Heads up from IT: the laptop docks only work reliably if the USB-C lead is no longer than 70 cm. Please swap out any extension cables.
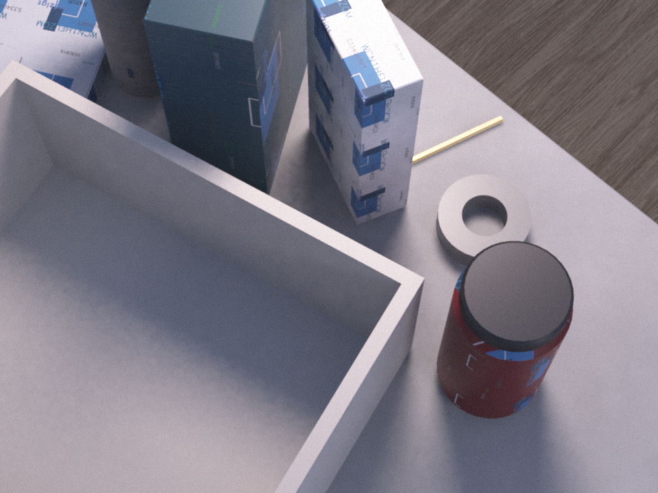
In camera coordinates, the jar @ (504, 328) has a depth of 68.5 cm.
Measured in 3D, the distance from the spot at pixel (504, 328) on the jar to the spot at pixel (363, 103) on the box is 15.5 cm.
